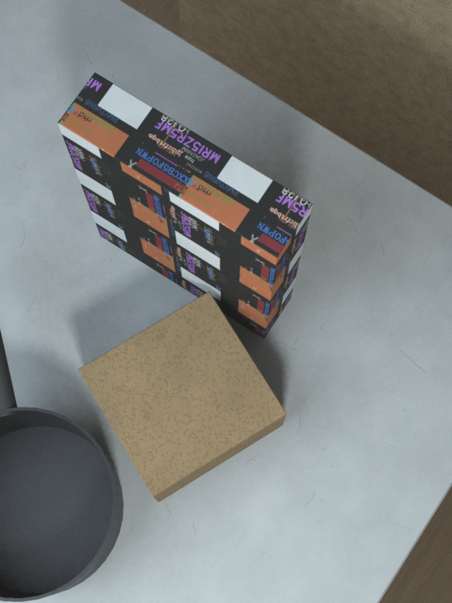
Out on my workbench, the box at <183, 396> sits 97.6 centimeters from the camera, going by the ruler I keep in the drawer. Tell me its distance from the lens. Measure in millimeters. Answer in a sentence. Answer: The depth of the box at <183, 396> is 976 mm.
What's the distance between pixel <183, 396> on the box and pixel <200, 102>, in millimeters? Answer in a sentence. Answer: A string stretched from pixel <183, 396> on the box to pixel <200, 102> would measure 341 mm.
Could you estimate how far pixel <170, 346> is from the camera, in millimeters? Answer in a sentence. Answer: The z-distance from the camera to pixel <170, 346> is 988 mm.
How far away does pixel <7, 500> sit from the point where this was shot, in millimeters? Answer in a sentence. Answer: The z-distance from the camera to pixel <7, 500> is 1031 mm.
